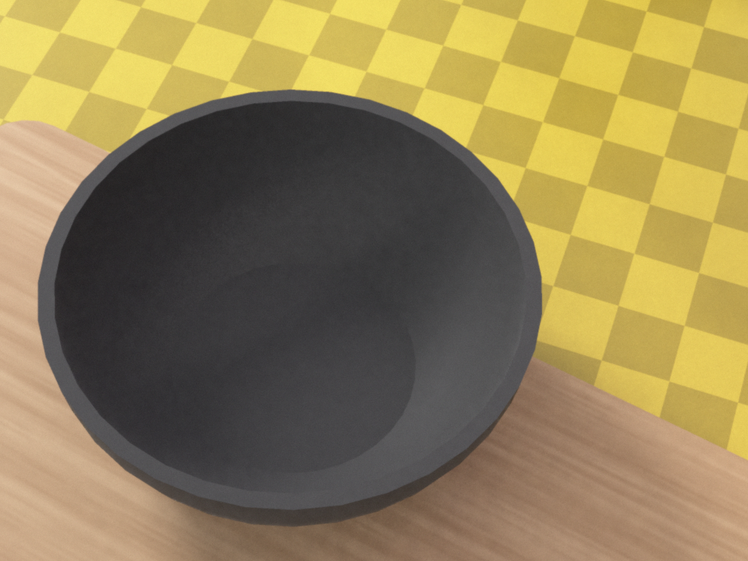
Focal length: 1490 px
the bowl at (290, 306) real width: 9.1 cm
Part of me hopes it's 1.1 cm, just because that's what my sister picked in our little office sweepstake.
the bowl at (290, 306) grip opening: 9.1 cm
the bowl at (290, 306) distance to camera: 30.4 cm
